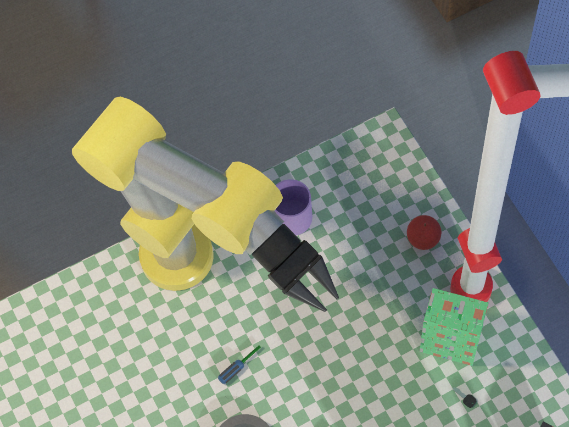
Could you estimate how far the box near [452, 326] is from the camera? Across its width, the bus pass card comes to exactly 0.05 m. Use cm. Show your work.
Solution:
Real size ≈ 10.0 cm
Edge pixels: (424, 319), (480, 334)
Size in pixels = √((480 - 424)² + (334 - 319)²) = 58 px
Focal length ≈ 1330 px
Distance = focal length · real size / size in pixels = 1330 · 10.0 / 58 = 229.3 cm
